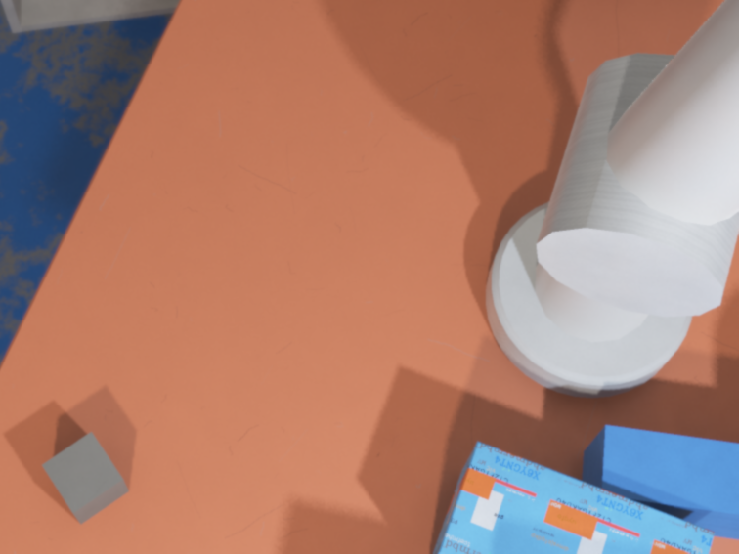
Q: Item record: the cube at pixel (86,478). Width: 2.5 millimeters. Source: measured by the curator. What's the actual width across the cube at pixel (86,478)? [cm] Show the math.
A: 2.5 millimeters can't be right, so I'll go by the picture.
Distance ≈ 80.3 cm
Edges: (60, 495), (111, 461)
Size in pixels = √((111 - 60)² + (495 - 461)²) = 61 px
Focal length ≈ 1410 px
True size = distance · size in pixels / focal length = 80.3 · 61 / 1410 = 3.5 cm
